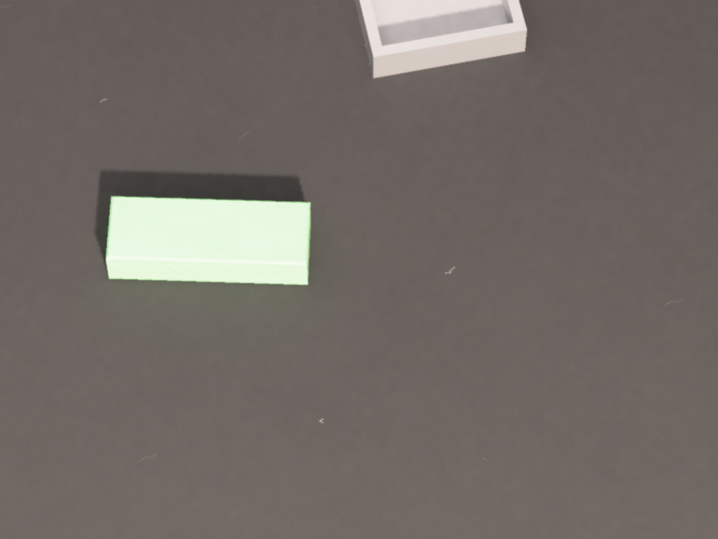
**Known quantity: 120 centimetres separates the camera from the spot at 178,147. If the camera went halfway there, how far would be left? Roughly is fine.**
60 centimetres

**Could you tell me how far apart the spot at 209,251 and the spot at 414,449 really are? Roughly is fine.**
11 centimetres

